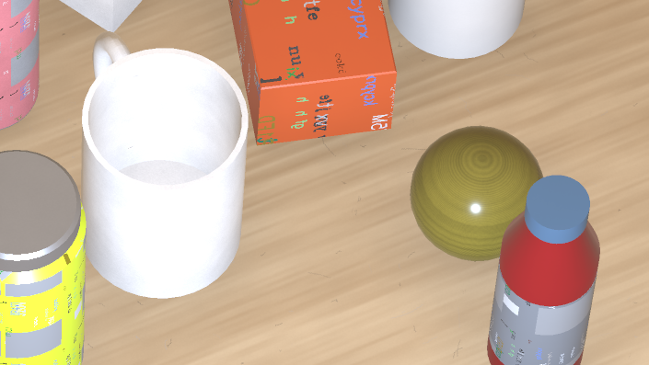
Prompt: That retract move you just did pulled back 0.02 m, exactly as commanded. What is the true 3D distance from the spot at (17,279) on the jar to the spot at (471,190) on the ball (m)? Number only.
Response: 0.25

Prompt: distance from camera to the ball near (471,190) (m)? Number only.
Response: 2.8

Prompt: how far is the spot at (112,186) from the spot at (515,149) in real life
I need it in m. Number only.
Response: 0.2

